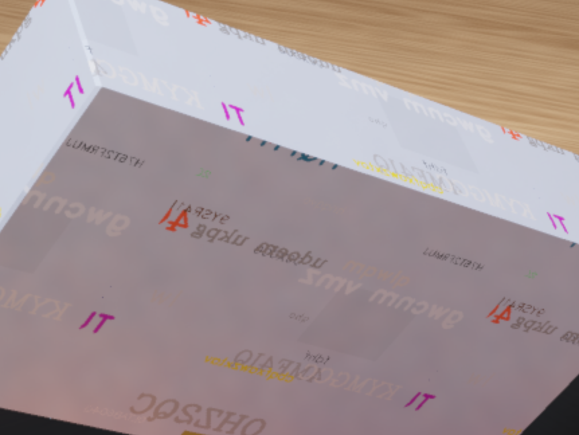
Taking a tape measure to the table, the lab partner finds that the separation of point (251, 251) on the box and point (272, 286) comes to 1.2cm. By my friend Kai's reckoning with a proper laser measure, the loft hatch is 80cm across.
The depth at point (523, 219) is 38.4cm.
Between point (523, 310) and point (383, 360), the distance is 3.2cm.
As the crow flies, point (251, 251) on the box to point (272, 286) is 1.2cm.
